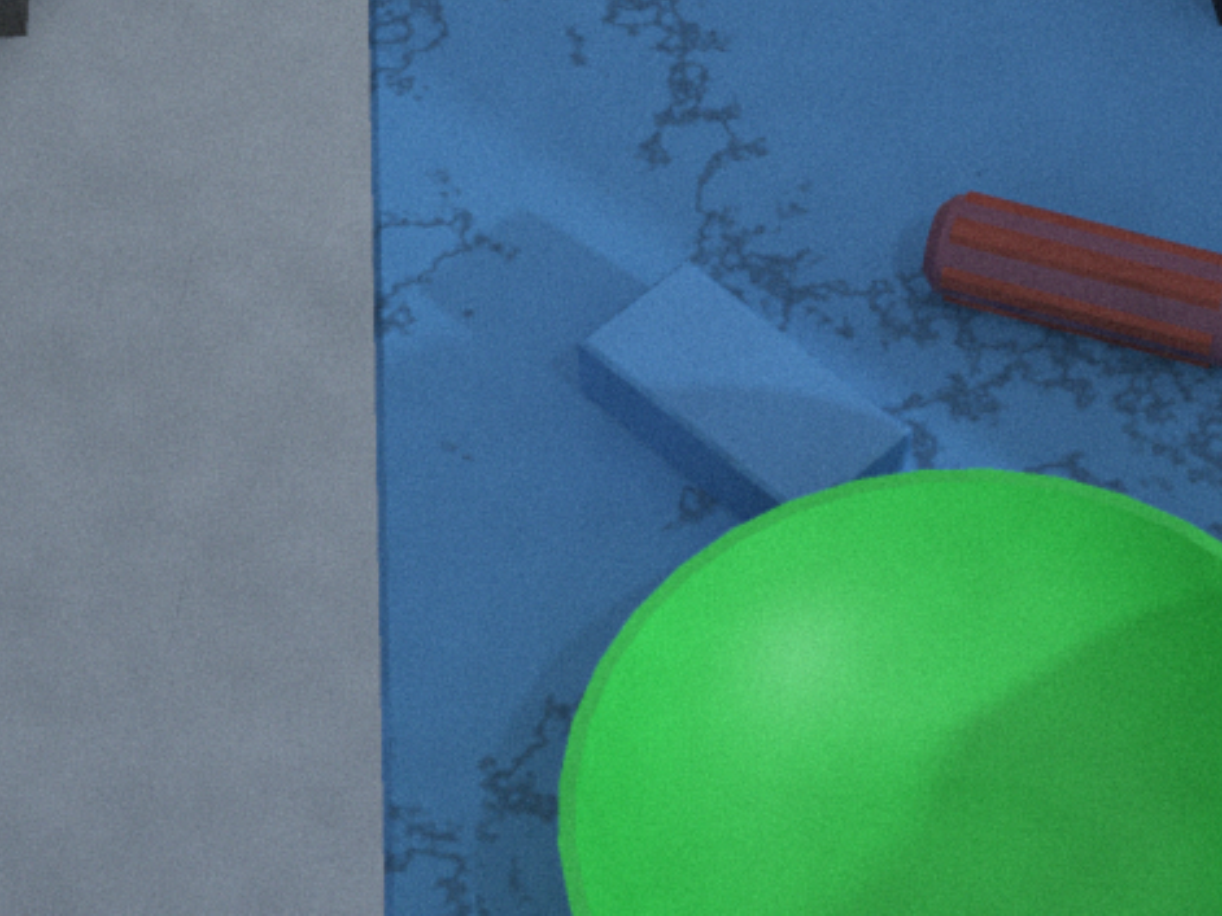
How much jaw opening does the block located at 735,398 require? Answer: 34 millimeters.
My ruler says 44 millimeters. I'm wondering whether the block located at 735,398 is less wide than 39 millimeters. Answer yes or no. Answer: No.
